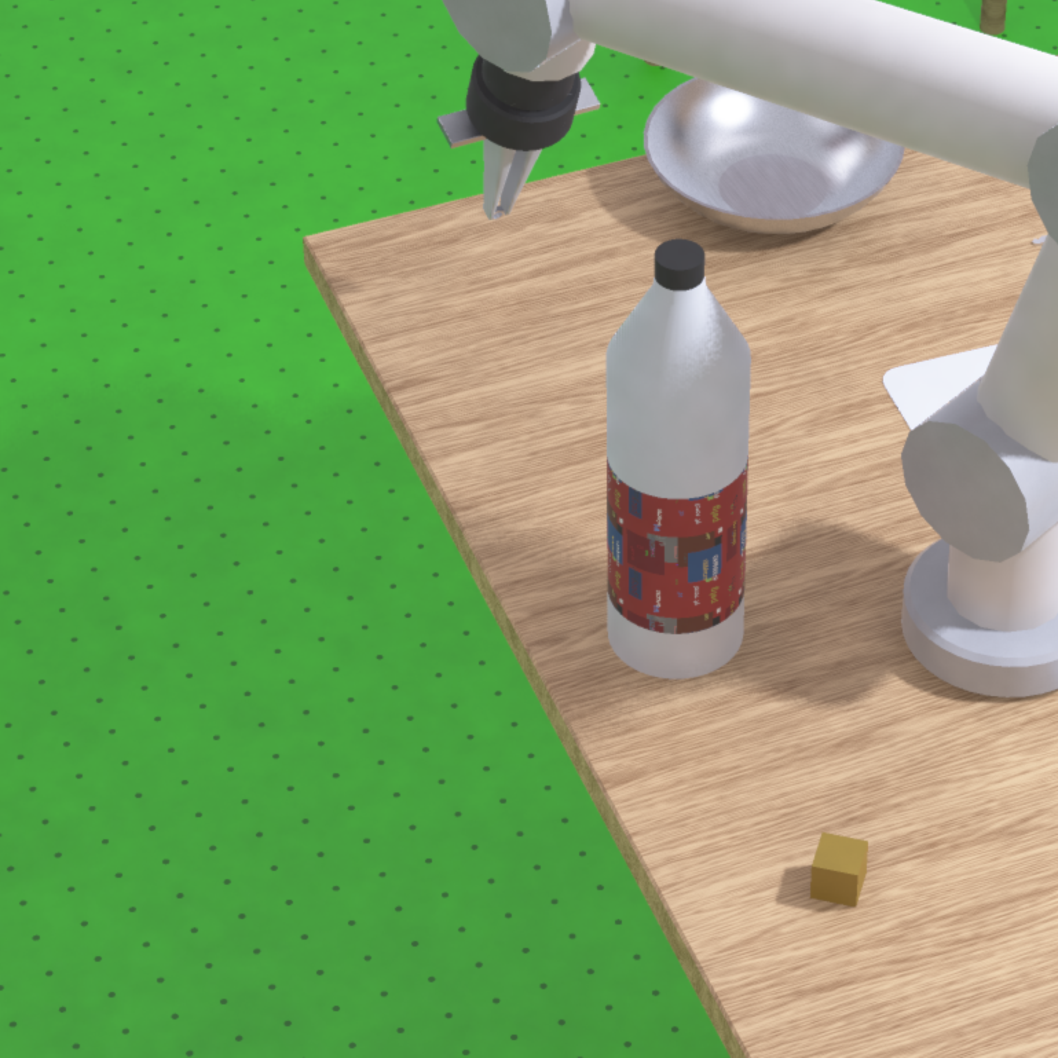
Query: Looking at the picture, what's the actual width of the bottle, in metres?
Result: 0.09 m
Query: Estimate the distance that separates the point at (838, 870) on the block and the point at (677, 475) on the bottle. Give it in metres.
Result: 0.26 m
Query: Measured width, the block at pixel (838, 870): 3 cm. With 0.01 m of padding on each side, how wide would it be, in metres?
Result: 0.05 m
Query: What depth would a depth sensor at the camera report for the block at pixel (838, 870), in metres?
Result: 2.1 m
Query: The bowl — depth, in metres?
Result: 2.63 m
